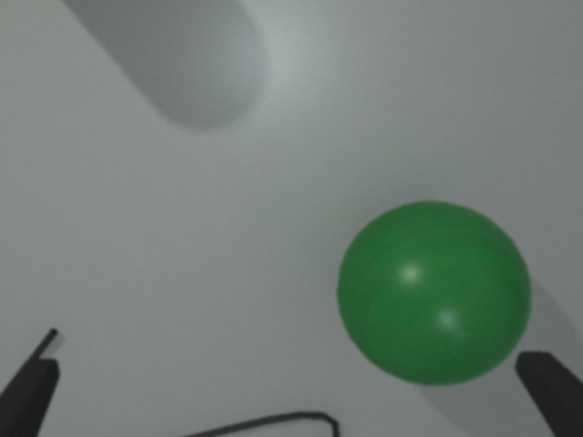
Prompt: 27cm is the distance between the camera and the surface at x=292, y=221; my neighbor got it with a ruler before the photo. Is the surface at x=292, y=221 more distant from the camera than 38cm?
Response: nope

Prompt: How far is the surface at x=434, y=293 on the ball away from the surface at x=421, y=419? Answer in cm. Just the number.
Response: 15.6

